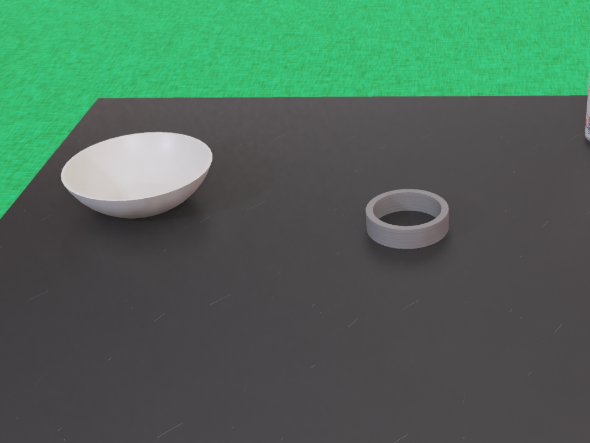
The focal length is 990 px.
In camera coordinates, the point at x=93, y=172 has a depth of 122.9 centimeters.
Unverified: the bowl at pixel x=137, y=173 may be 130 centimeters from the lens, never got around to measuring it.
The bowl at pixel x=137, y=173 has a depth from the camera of 125.2 centimeters.
